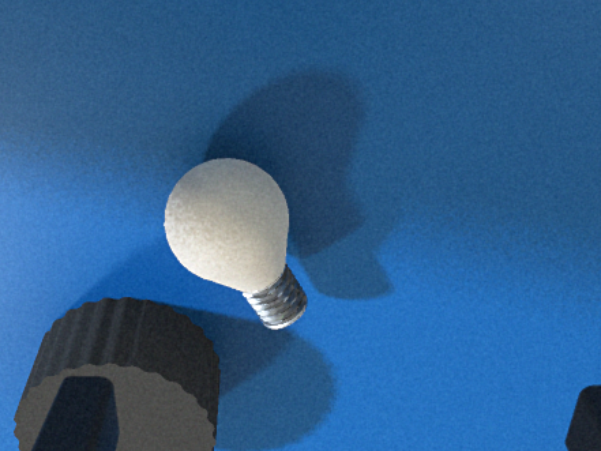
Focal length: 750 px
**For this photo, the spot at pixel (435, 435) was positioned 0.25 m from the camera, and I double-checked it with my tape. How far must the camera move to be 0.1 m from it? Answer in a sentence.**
It works out to 0.15 m.

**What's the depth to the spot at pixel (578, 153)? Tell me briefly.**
0.195 m.

